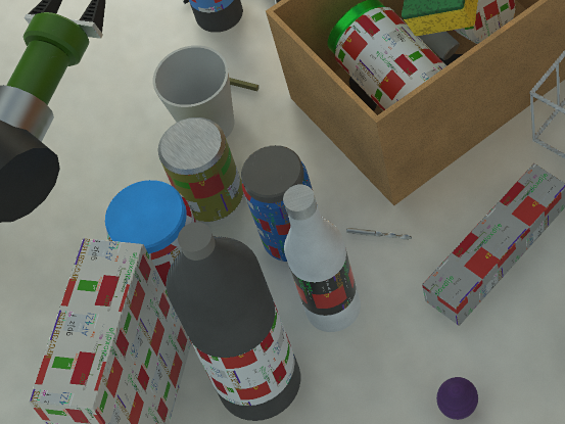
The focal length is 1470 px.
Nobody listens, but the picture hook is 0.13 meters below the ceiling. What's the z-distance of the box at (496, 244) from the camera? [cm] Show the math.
Real size ≈ 5.7 cm
Edges: (477, 226), (516, 261)
Size in pixels = √((516 - 477)² + (261 - 226)²) = 52 px
Distance = focal length · real size / size in pixels = 1470 · 5.7 / 52 = 161.1 cm
